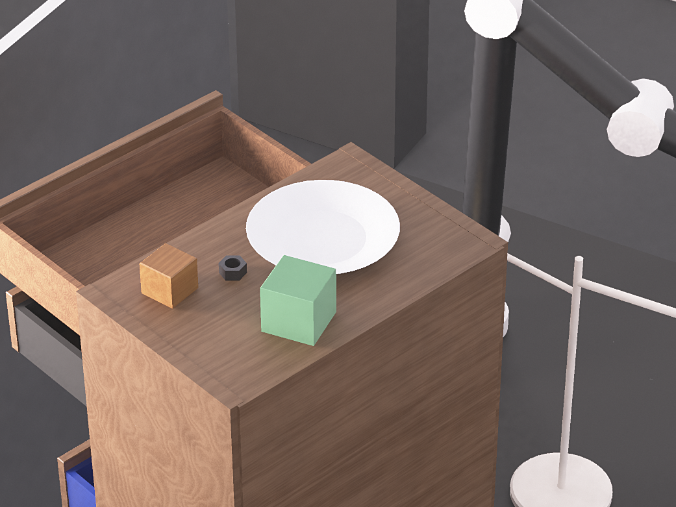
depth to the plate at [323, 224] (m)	2.6
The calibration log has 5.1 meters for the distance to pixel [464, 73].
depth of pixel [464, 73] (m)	5.1
